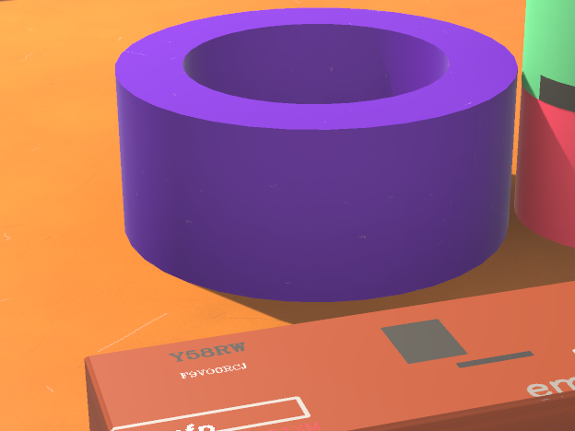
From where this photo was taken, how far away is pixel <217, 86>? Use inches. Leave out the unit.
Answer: 16.4
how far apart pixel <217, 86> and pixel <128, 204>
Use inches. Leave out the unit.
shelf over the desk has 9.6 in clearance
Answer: 2.1
